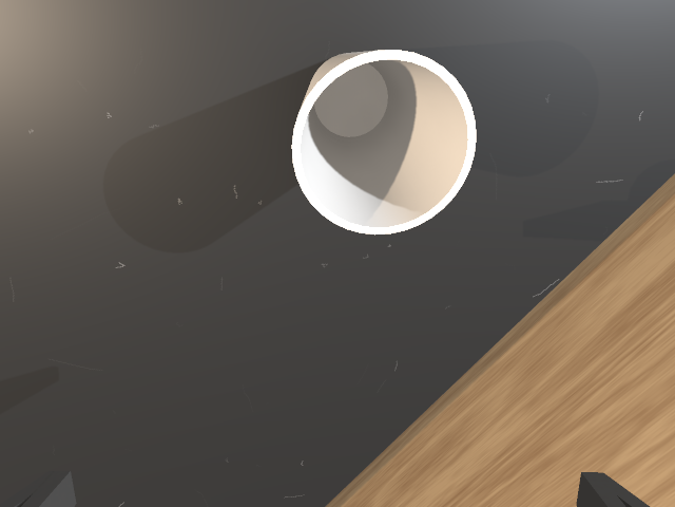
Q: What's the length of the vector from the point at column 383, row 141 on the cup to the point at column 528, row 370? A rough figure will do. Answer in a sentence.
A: Between the point at column 383, row 141 on the cup and the point at column 528, row 370, the distance is 59cm.
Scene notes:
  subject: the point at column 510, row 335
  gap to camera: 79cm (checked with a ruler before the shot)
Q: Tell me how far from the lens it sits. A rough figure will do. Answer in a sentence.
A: The point at column 510, row 335 sits 79cm from the camera.
